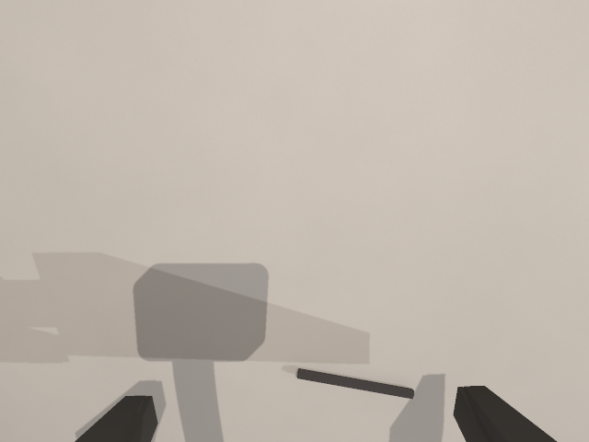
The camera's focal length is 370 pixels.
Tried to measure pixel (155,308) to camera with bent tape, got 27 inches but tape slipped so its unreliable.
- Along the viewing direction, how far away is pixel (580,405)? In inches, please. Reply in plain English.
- Pixel (580,405) sits 5.8 inches from the camera.
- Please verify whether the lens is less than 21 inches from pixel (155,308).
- yes
